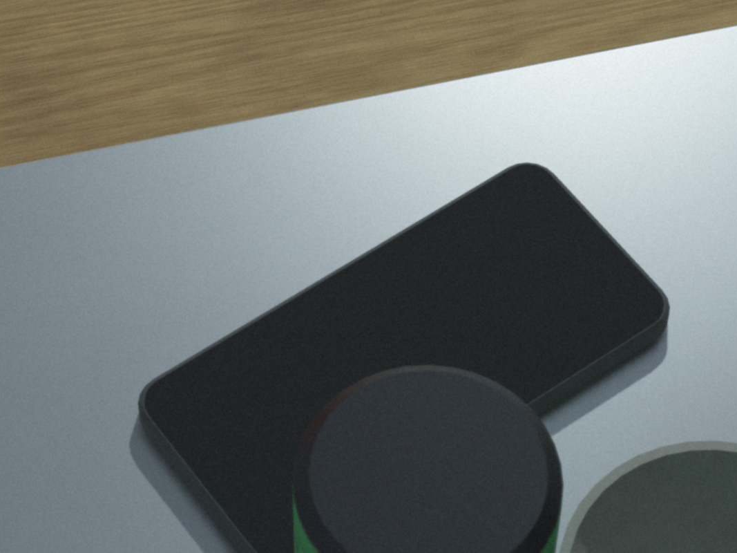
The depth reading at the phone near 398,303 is 0.825 m.
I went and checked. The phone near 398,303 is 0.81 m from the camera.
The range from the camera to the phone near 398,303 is 0.81 m.
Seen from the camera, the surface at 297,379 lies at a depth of 0.795 m.
